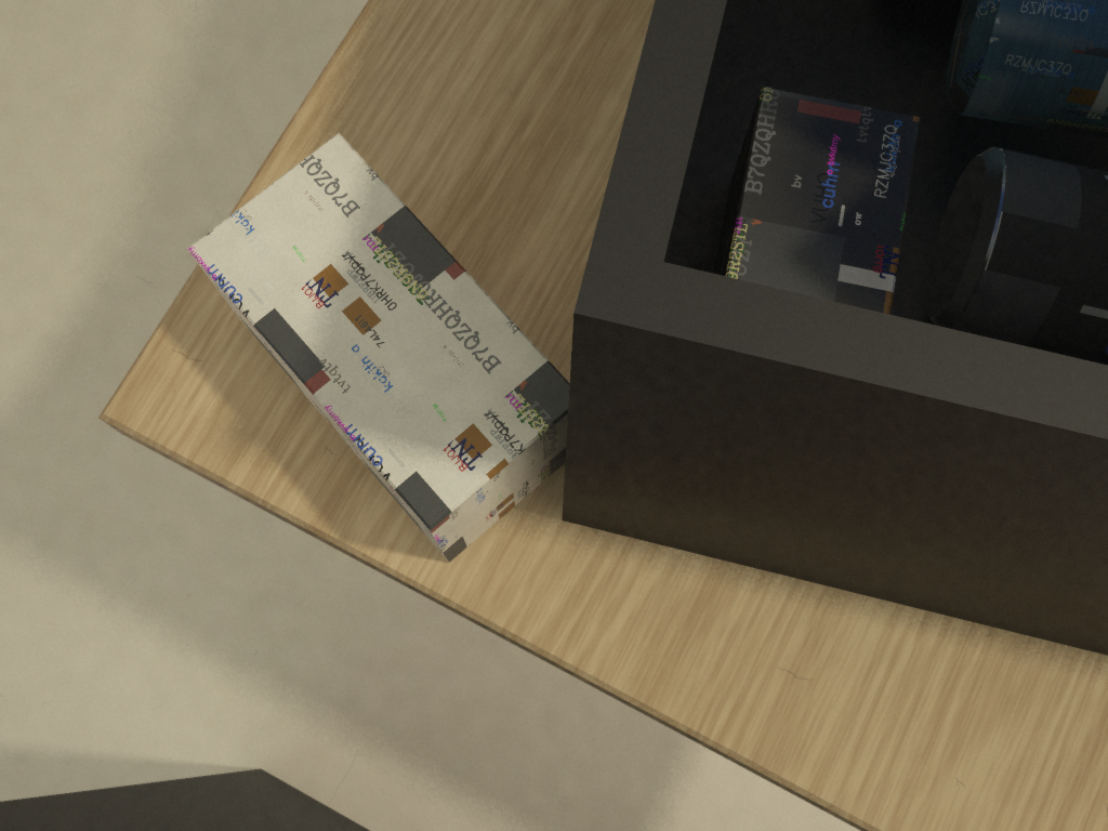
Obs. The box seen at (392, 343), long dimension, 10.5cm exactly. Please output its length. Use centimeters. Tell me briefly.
10.5cm.
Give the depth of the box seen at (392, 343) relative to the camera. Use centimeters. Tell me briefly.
29.1cm from the camera.
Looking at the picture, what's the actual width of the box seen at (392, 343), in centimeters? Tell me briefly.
5cm
